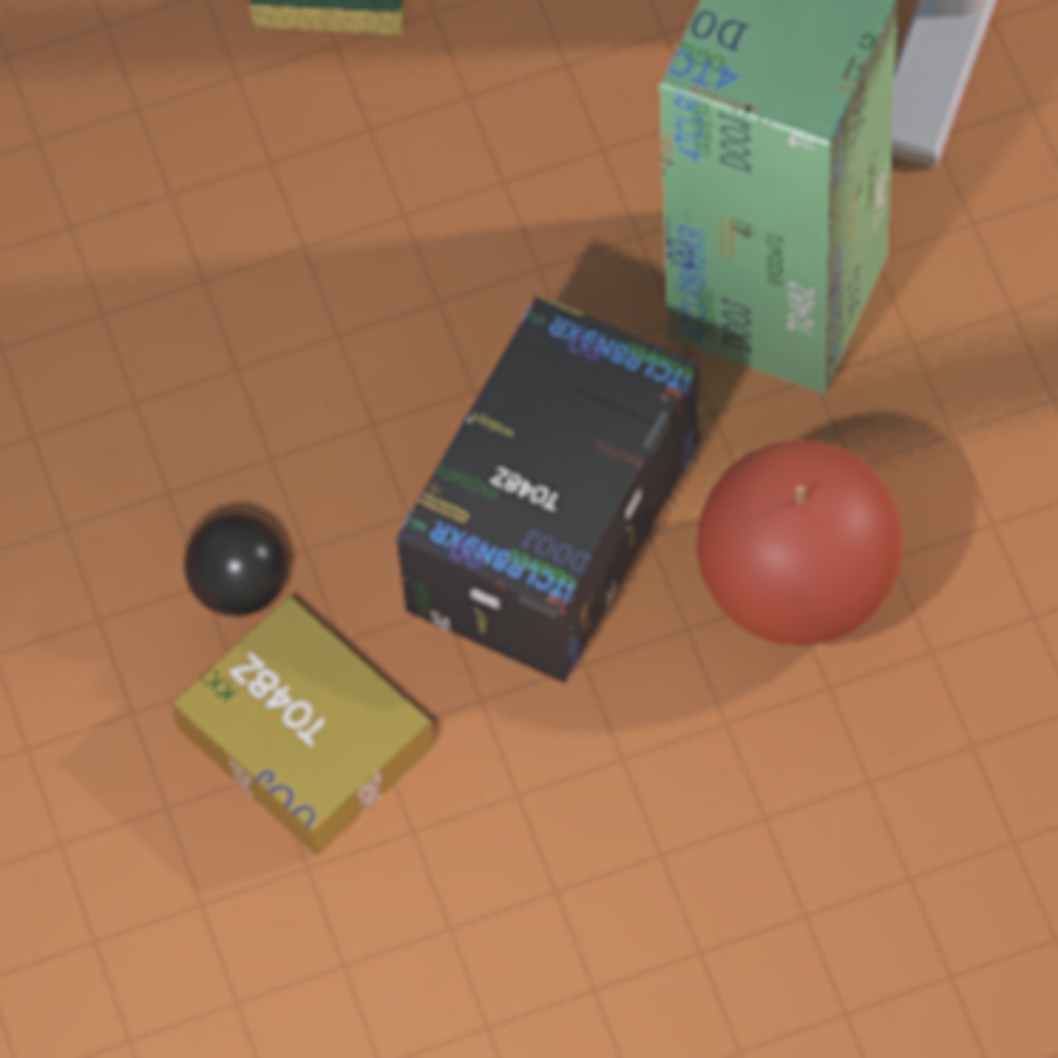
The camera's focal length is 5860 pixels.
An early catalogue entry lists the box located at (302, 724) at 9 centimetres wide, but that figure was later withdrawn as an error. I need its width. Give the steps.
Depth ~ 232.7 cm
Endpoints: (227, 656), (380, 795)
Size in pixels = sqrt((380 - 227)**2 + (795 - 656)**2) = 207 px
Real size = depth * size in pixels / focal length = 232.7 * 207 / 5860 = 8.2 cm
